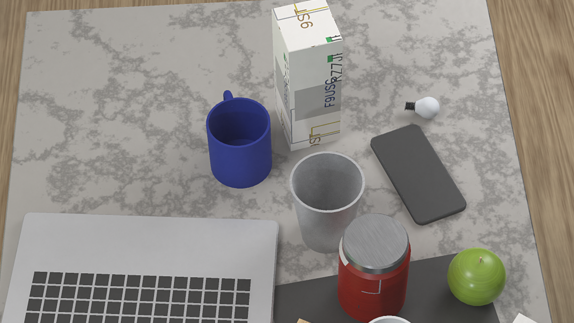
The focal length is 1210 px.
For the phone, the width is 0.07 m.
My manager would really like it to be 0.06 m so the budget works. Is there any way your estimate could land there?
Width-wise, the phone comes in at 0.07 m.
